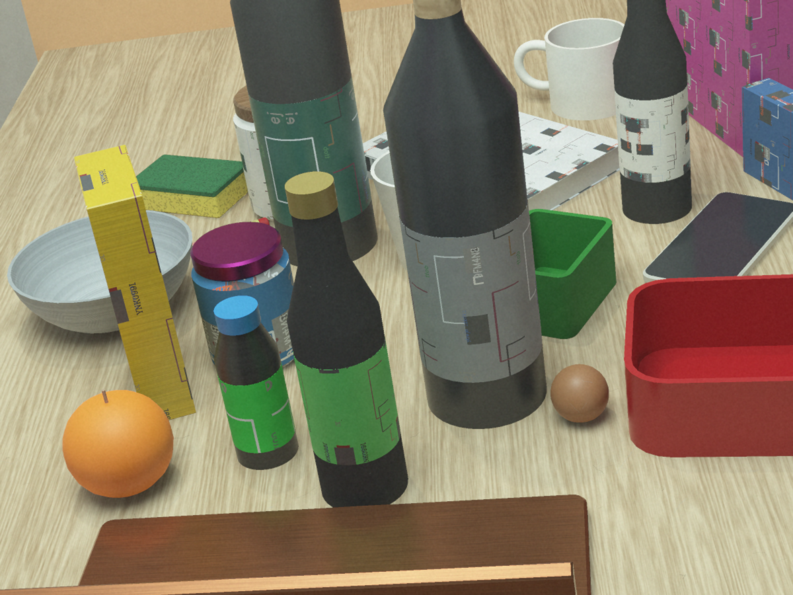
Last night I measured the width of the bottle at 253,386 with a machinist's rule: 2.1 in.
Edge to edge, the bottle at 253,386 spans 2.1 in.
